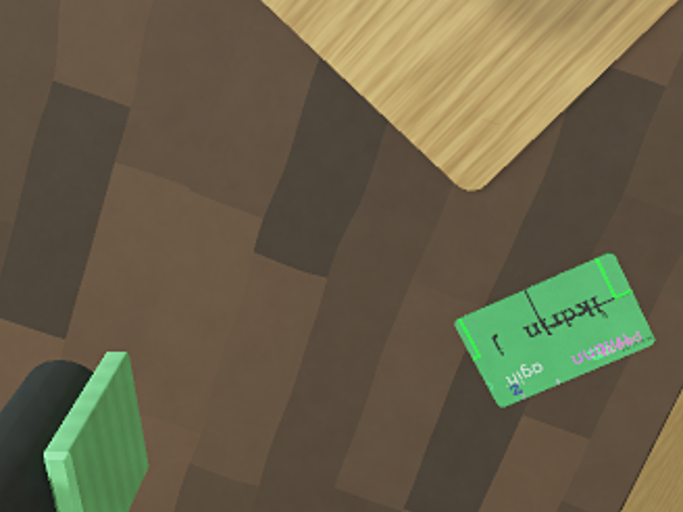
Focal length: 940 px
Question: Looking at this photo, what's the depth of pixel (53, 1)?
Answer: 437 mm.

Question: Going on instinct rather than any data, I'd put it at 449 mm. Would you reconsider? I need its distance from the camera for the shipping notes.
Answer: 437 mm.

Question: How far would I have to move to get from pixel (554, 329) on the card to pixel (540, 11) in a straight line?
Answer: 156 mm.

